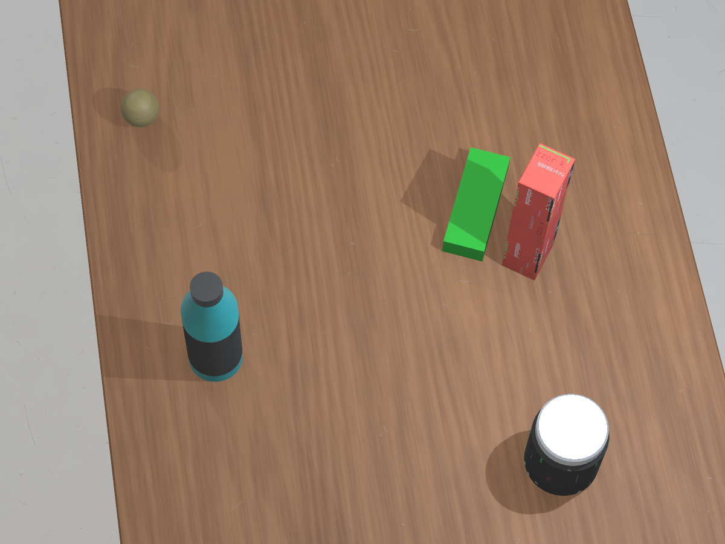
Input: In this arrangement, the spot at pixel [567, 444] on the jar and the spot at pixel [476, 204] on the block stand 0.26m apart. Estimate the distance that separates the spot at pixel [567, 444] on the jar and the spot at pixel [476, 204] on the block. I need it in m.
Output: 0.26m
